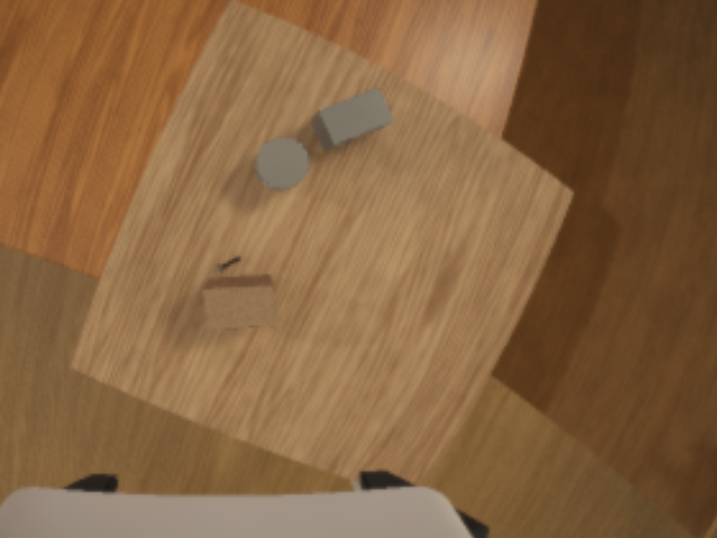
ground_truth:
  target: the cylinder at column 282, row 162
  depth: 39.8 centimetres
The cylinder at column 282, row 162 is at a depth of 39.8 centimetres.
